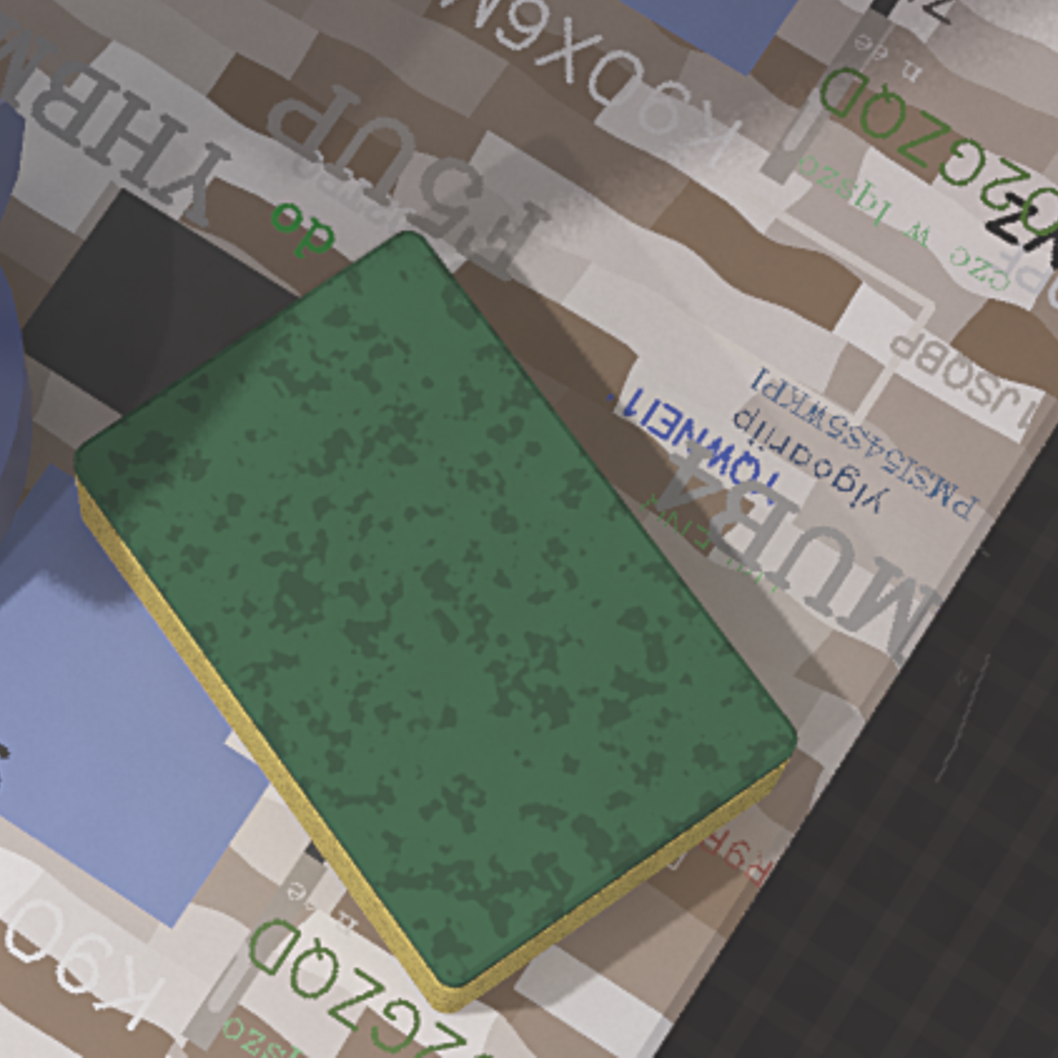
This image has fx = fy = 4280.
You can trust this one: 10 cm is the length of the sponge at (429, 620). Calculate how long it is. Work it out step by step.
Physical span = 10.0 cm (given)
So the length is 10.0 cm.
